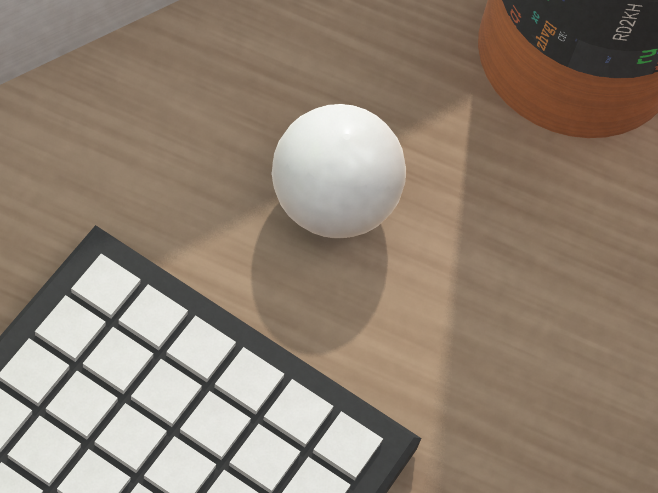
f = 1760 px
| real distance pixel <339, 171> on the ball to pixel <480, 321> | 7 centimeters |
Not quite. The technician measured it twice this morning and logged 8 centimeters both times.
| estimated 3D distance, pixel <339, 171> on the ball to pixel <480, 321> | 8 centimeters |
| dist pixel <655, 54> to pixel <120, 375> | 22 centimeters |
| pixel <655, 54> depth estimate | 64 centimeters |
